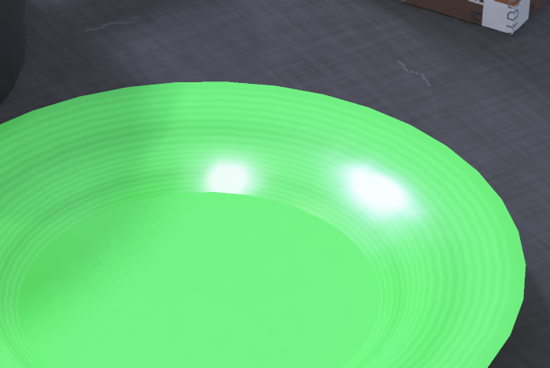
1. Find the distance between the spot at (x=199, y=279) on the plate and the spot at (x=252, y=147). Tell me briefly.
It's about 0.047 meters.
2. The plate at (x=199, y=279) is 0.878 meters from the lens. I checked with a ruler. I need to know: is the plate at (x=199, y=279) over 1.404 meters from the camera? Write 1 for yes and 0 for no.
0
